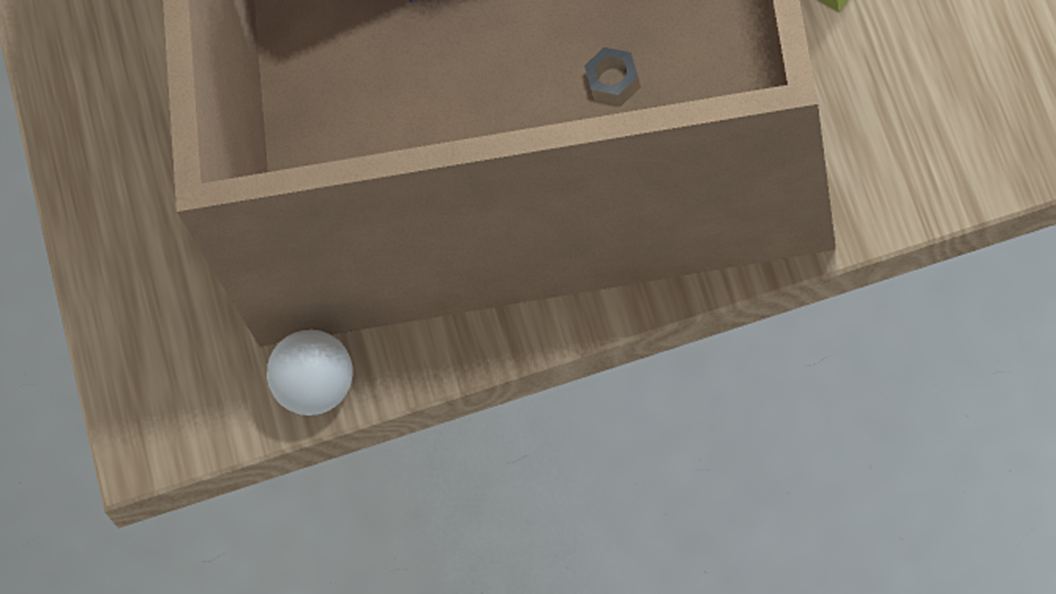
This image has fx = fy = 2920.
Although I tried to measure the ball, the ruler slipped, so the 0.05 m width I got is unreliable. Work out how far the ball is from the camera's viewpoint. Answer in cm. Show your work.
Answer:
Actual size ~ 4.1 cm
Edge pixels: (267, 372), (351, 372)
Size in pixels = 351 - 267 = 84 px
Depth = focal length * actual size / size in pixels = 2920 * 4.1 / 84 = 142.5 cm
